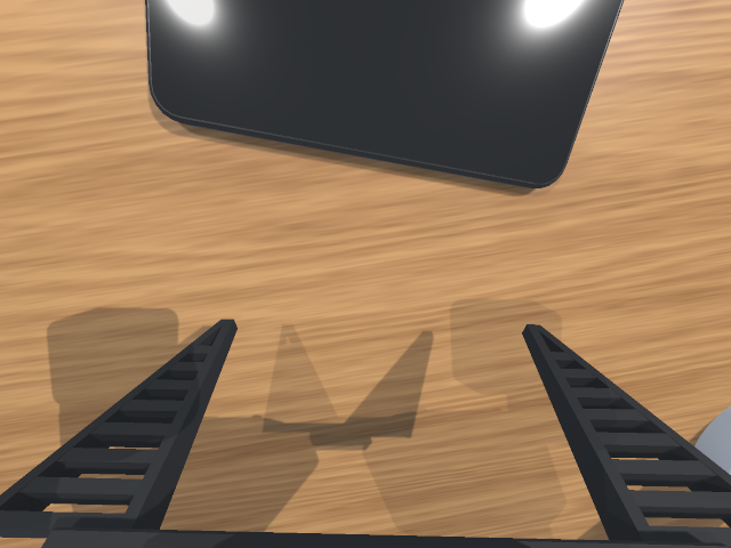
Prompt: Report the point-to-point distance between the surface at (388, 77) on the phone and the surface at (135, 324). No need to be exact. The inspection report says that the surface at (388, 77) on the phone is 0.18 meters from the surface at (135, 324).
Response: 0.18 meters

